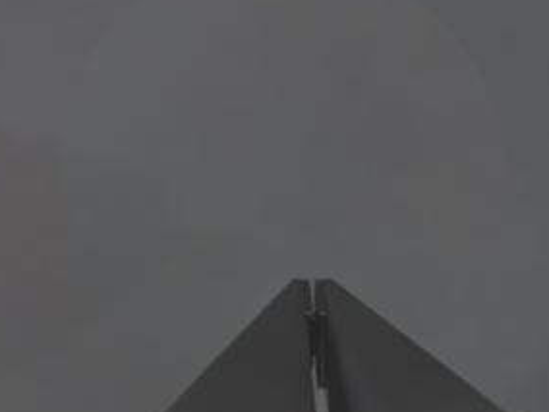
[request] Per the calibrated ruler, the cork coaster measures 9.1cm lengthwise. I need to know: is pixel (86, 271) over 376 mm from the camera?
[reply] no
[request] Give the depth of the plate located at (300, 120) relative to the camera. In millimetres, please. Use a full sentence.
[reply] Seen from the camera, the plate located at (300, 120) lies at a depth of 238 mm.
